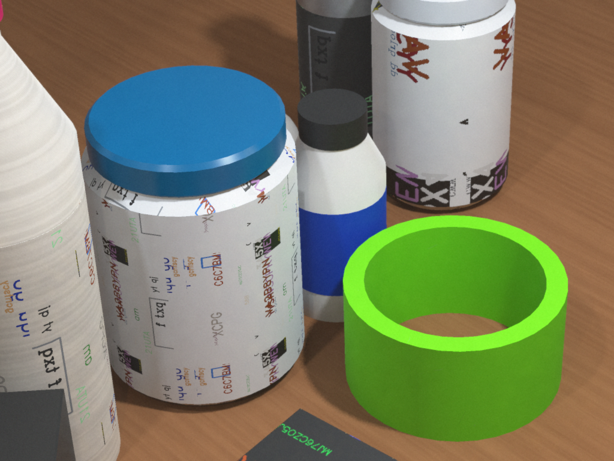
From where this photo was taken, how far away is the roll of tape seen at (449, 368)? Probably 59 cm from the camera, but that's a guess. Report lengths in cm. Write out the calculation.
Actual size ≈ 9.1 cm
Endpoints: (344, 328), (564, 328)
Apparent size = 564 - 344 = 220 px
Focal length ≈ 1550 px
Distance from the camera = focal length · actual size / apparent size = 1550 · 9.1 / 220 = 64.1 cm
